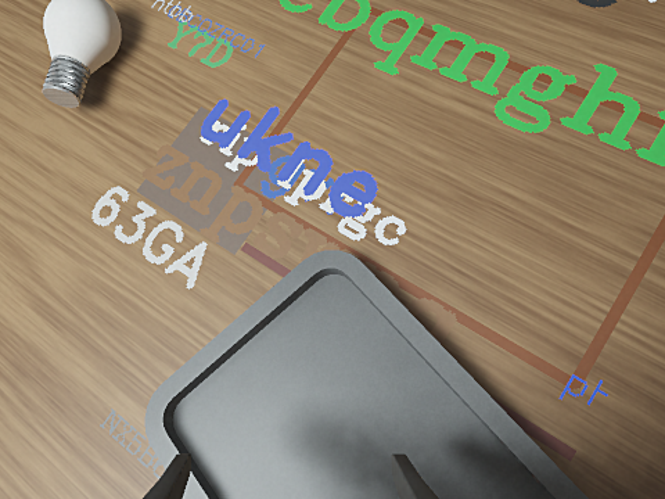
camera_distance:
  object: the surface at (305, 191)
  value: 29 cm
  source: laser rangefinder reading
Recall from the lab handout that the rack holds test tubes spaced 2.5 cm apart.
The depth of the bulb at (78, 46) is 30.9 cm.
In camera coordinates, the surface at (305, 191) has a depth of 29 cm.
